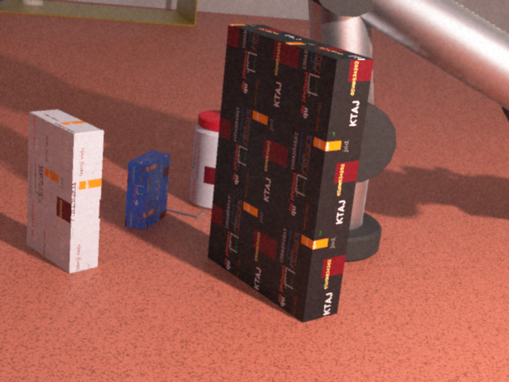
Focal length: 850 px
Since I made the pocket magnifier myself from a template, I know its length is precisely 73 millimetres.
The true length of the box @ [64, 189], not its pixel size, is 178 millimetres.
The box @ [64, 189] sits 959 millimetres from the camera.
